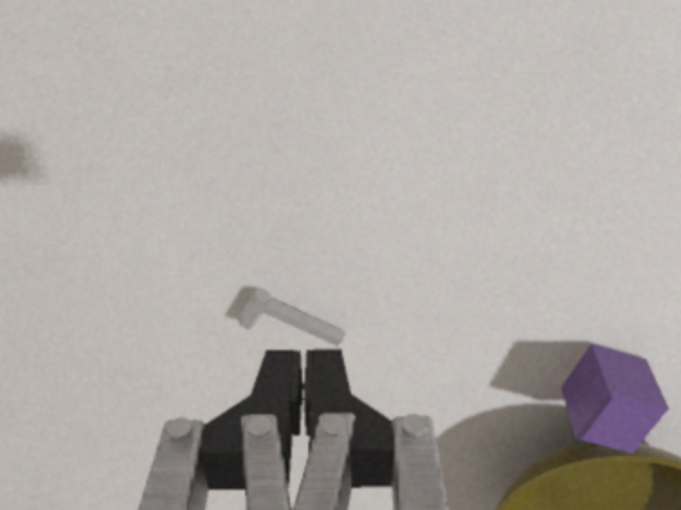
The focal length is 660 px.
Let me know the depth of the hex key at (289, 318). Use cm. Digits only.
25.9
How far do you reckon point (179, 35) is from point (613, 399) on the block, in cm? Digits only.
19.5
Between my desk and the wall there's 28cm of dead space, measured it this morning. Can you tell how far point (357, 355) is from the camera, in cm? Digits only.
27.7
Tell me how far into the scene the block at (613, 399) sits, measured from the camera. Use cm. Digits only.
24.3
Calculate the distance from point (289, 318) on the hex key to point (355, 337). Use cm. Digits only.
3
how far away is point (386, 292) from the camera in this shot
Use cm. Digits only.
25.7
